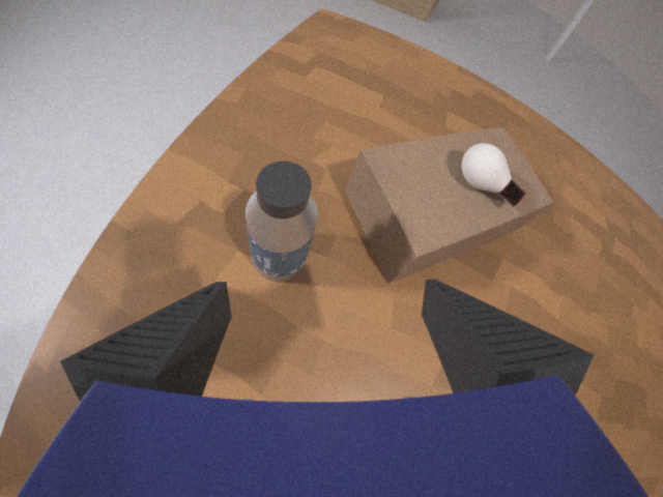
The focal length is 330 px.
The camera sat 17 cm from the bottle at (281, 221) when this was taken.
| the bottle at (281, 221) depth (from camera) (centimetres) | 17 |
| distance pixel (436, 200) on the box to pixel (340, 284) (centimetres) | 10 |
